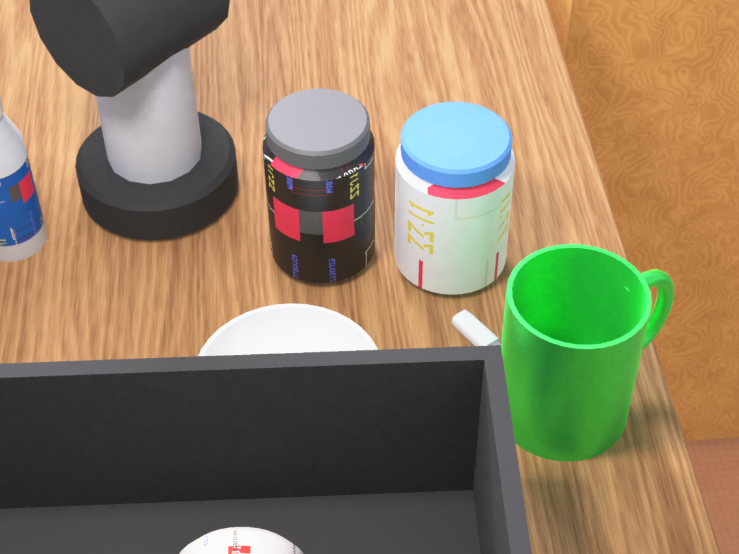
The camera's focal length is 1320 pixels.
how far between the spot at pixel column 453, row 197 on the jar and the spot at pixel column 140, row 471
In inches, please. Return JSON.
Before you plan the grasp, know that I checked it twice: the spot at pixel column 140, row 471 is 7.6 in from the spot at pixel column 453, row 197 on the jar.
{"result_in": 7.6}

